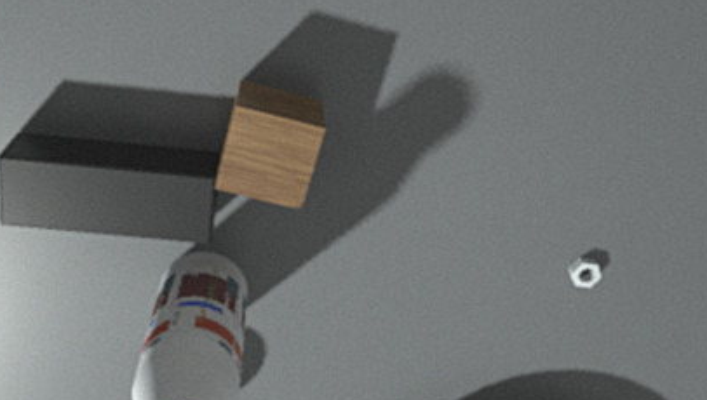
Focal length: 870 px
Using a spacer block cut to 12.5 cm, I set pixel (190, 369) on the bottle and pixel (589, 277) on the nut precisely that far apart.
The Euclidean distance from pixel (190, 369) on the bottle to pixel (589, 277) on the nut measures 12.5 cm.
